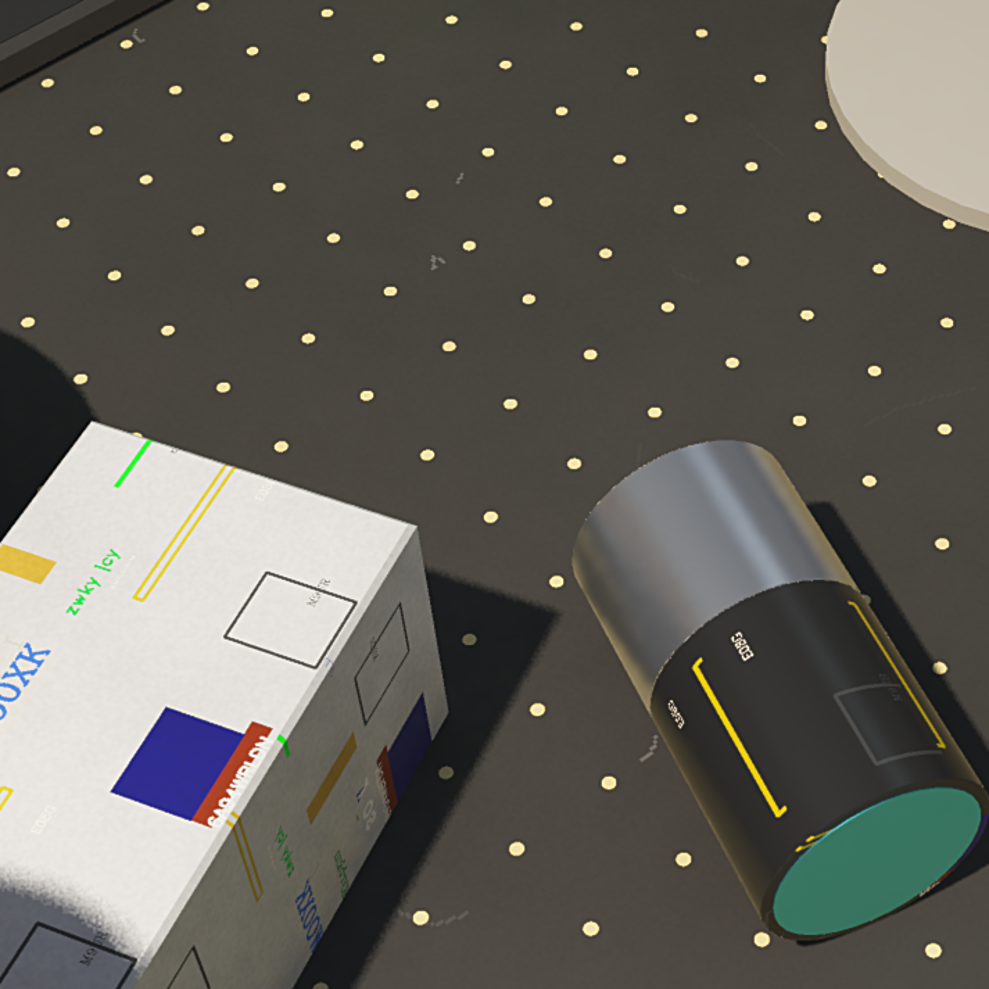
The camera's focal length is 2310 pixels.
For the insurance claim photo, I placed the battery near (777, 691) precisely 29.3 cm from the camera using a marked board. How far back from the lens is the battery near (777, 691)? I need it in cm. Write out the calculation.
Distance ≈ 29.3 cm, as given
There's nothing to calculate: the depth is 29.3 cm.
